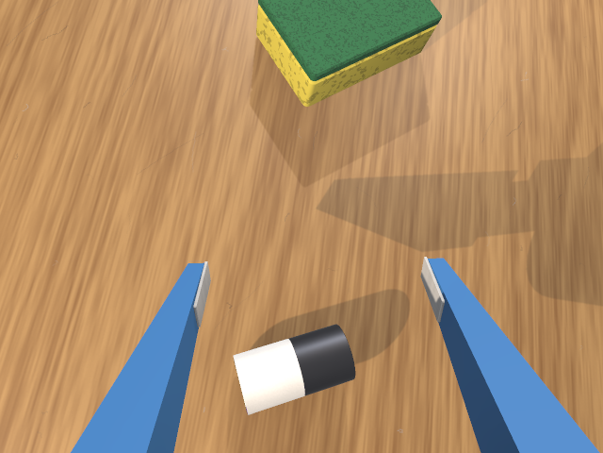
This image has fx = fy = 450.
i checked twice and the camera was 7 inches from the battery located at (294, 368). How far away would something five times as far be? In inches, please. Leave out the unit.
35
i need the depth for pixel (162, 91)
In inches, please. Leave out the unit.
9
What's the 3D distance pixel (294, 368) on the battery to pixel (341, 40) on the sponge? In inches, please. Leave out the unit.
6
